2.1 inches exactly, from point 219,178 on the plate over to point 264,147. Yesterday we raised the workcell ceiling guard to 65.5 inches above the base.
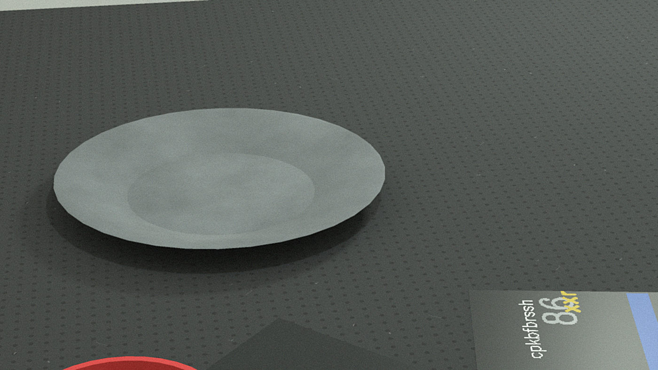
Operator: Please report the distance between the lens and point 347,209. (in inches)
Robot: 35.5 inches
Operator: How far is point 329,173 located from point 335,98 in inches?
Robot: 6.1 inches
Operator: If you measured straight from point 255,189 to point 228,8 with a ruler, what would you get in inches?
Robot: 15.3 inches
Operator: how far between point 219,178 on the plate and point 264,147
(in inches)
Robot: 2.1 inches
